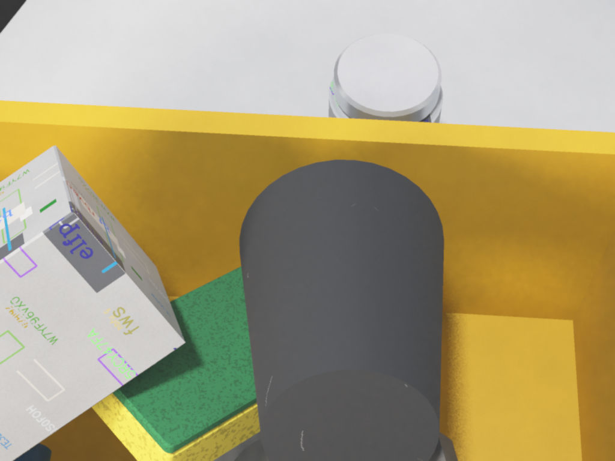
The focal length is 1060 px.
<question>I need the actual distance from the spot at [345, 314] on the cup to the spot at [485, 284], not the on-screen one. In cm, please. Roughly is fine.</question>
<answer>23</answer>
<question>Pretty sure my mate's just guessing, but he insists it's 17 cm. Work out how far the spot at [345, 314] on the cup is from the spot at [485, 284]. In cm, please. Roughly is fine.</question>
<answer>23</answer>
